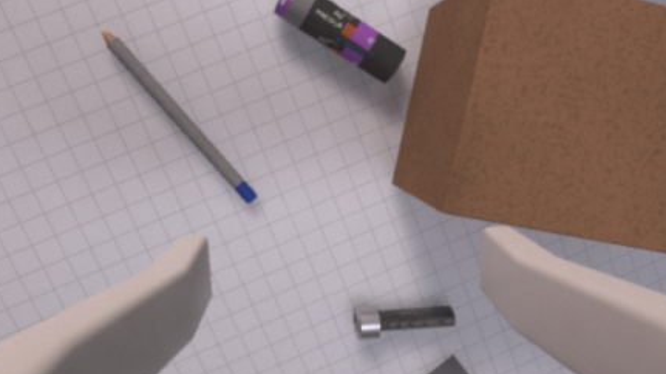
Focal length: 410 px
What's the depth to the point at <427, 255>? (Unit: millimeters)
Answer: 252
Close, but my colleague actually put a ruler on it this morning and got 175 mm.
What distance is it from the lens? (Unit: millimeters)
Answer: 175
